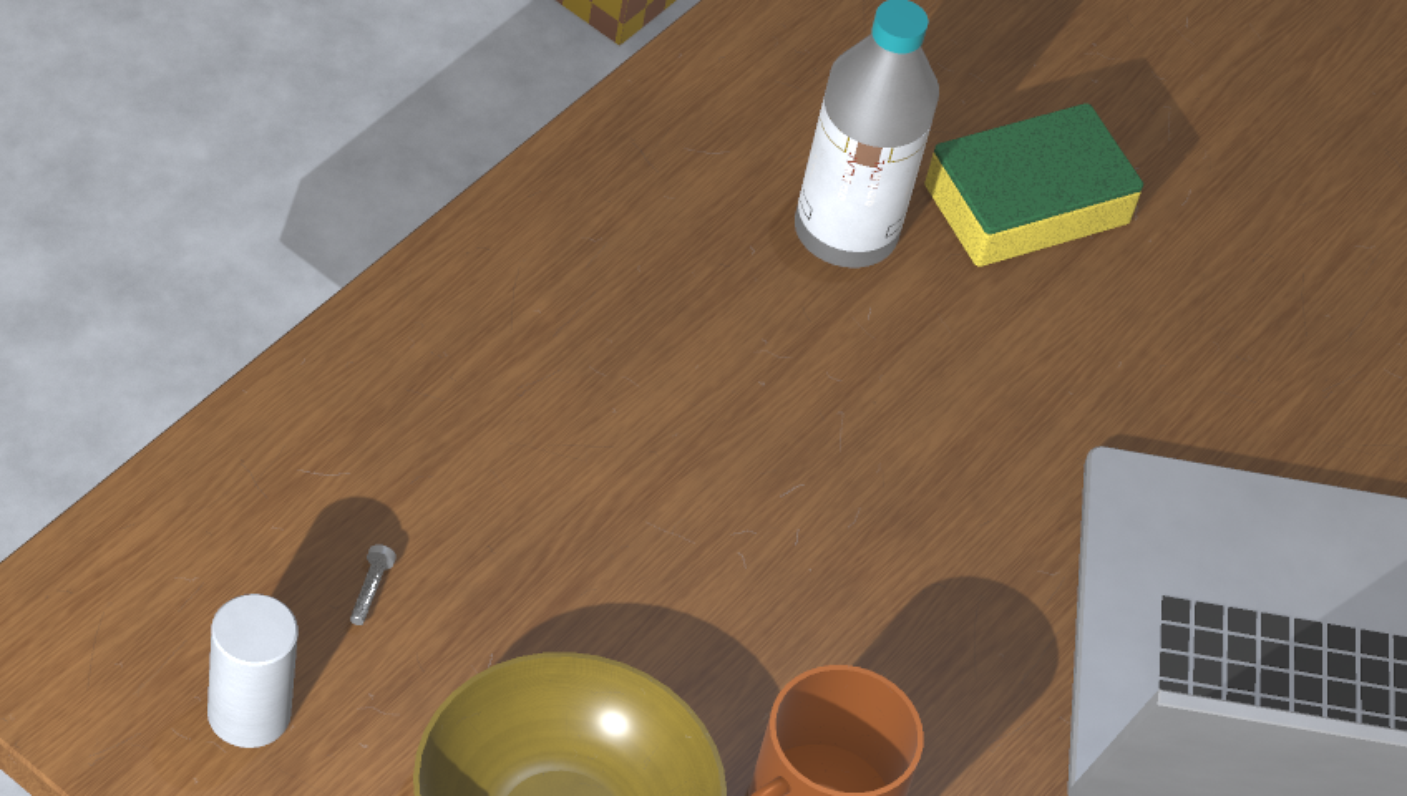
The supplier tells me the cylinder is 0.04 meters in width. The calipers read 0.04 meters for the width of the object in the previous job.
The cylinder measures 0.04 meters across.
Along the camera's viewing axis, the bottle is 1.87 meters out.
